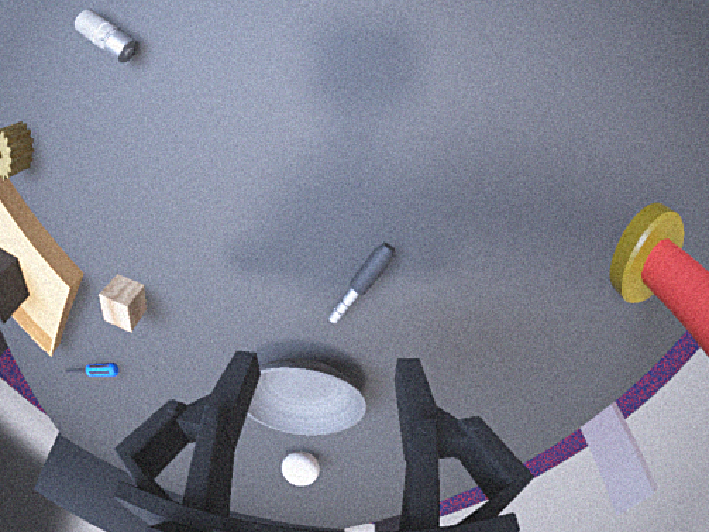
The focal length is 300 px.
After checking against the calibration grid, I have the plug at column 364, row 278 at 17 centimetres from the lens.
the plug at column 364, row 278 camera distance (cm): 17
